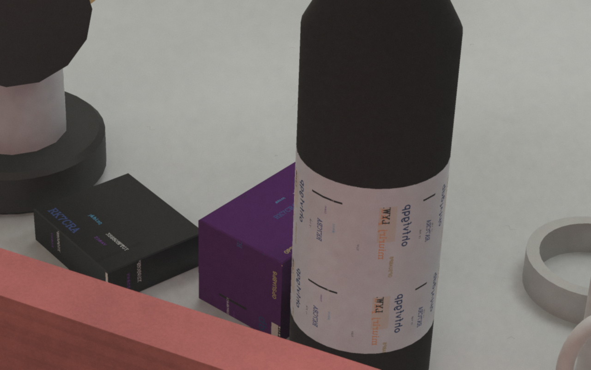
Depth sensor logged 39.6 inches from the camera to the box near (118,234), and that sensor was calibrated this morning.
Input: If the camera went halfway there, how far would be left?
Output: 19.8 inches.
